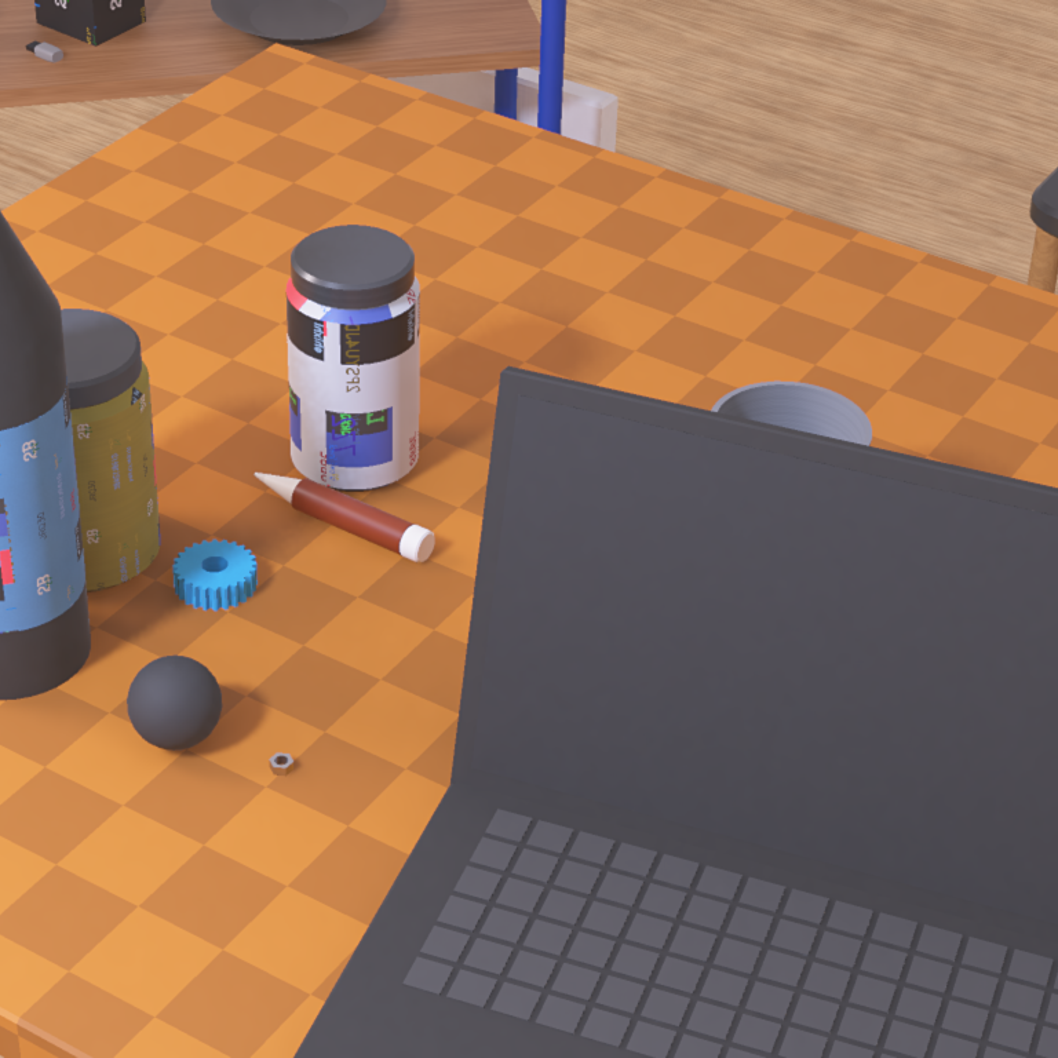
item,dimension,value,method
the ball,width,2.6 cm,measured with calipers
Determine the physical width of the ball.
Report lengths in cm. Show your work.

Actual span = 2.6 cm (your figure)
So the width is 2.6 cm.
